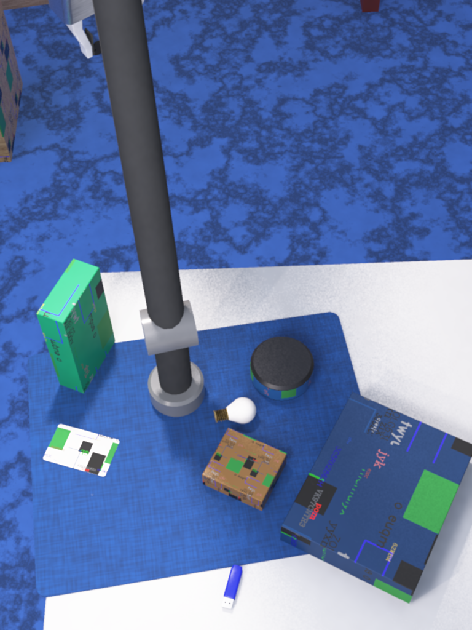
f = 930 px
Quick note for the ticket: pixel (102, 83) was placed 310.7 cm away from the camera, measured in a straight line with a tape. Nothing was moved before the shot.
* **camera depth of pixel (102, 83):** 310.7 cm
